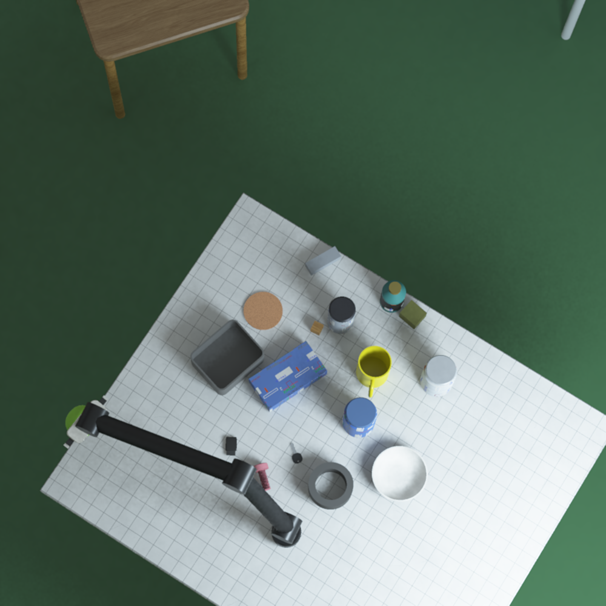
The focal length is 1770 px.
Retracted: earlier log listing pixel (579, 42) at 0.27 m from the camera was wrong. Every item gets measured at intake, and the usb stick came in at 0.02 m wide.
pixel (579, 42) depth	5.3 m
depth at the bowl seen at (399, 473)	4.31 m
